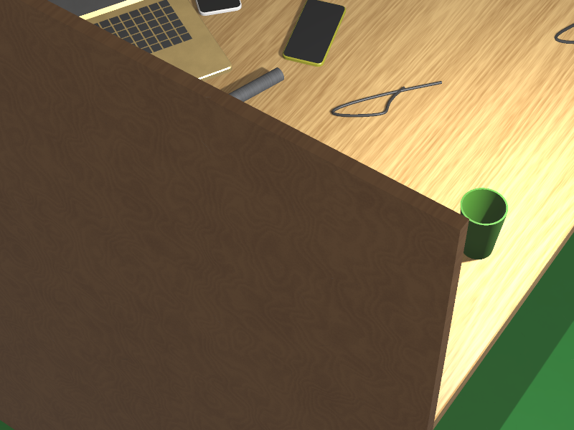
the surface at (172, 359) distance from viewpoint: 2.24 meters
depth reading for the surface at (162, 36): 2.41 meters
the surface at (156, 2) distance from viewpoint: 2.47 meters
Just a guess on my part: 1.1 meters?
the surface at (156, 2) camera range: 2.47 meters
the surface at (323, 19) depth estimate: 2.44 meters
